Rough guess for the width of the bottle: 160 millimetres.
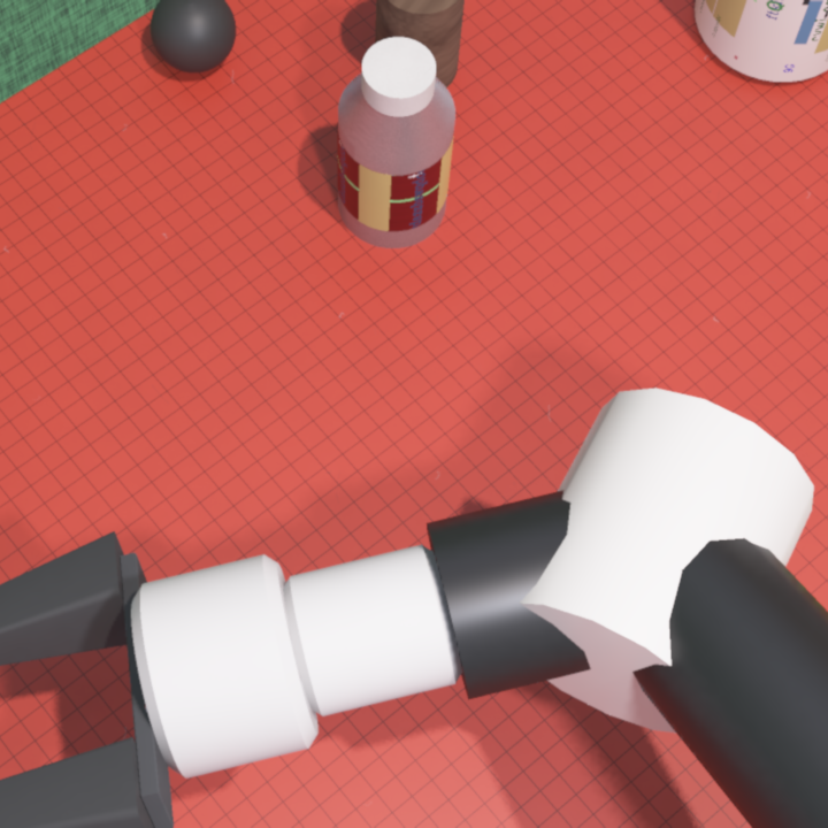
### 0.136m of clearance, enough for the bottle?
Yes

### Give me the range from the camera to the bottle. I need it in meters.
0.727m

